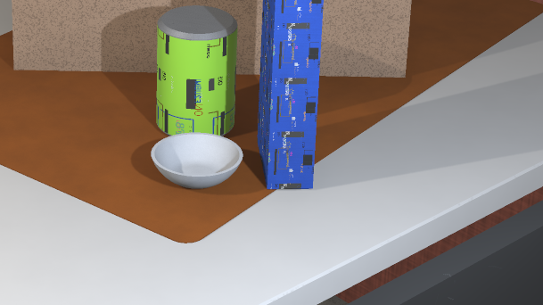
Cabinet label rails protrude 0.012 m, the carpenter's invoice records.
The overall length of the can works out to 0.12 m.
